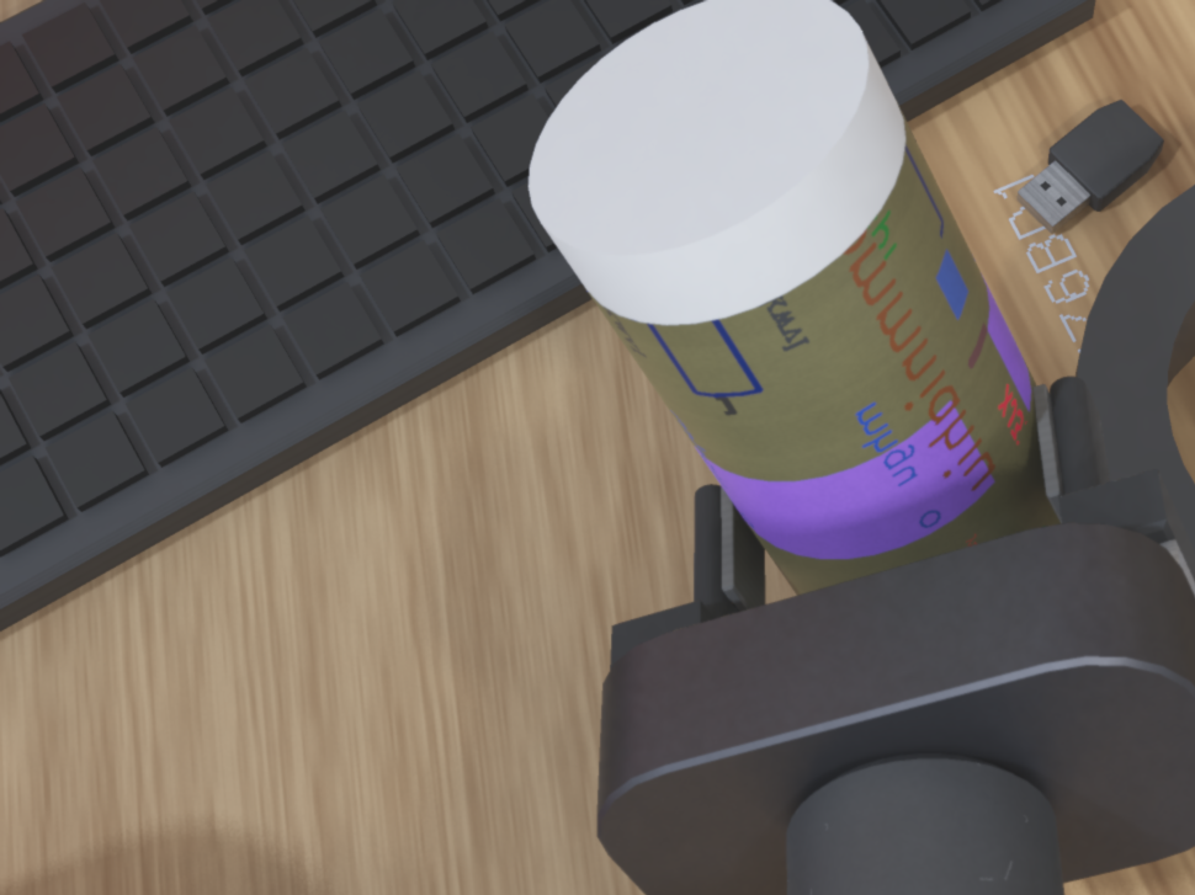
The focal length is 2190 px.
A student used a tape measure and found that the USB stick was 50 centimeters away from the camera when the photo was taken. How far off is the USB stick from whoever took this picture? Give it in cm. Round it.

50 centimeters

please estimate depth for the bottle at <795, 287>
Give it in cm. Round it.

32 centimeters

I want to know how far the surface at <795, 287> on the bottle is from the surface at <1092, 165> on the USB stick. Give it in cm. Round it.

20 centimeters

